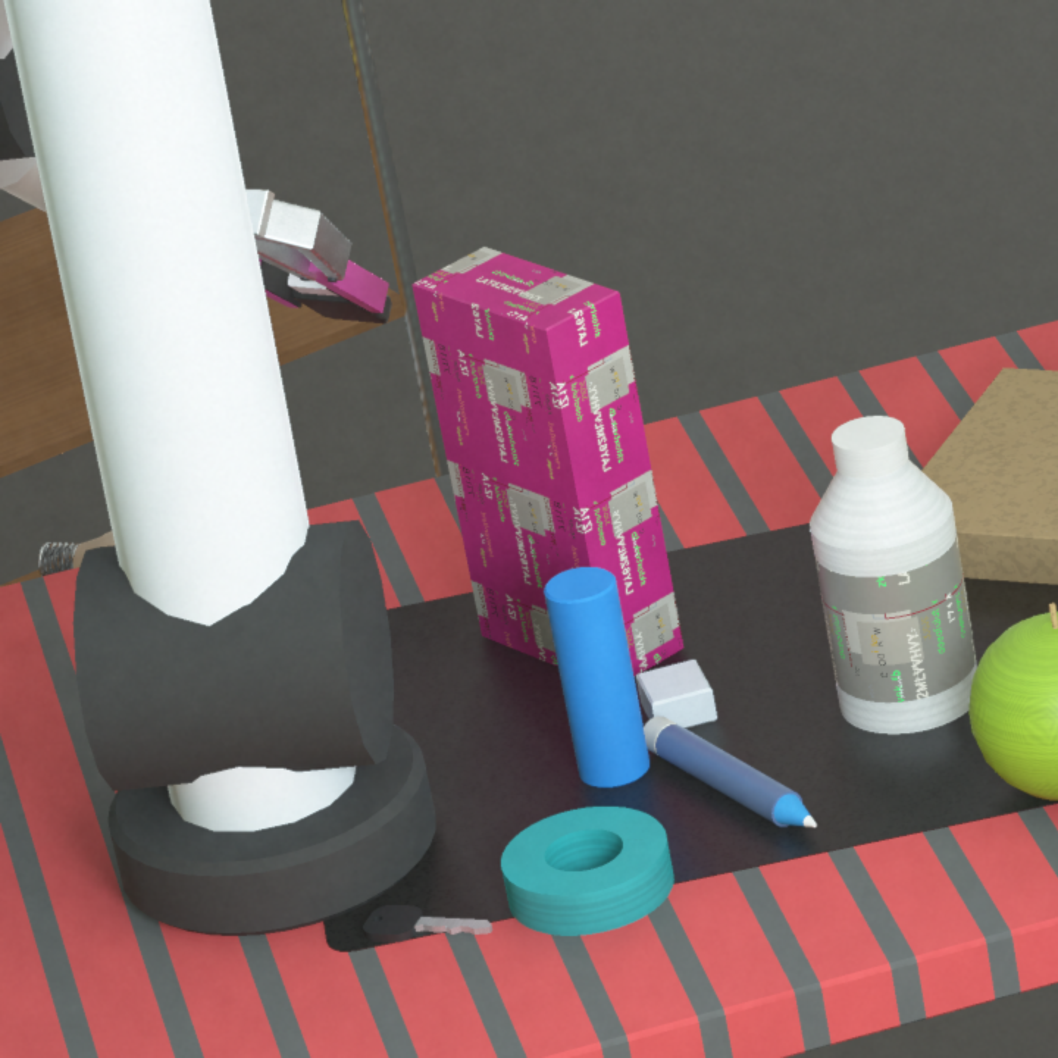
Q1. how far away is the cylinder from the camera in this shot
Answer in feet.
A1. 7.8

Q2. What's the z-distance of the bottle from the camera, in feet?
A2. 7.8

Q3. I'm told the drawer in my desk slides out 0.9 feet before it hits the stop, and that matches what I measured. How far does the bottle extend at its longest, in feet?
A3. 0.4

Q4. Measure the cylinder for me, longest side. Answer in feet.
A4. 0.3

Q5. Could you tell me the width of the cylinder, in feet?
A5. 0.1

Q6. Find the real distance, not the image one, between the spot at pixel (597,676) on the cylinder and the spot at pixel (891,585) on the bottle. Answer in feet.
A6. 0.4

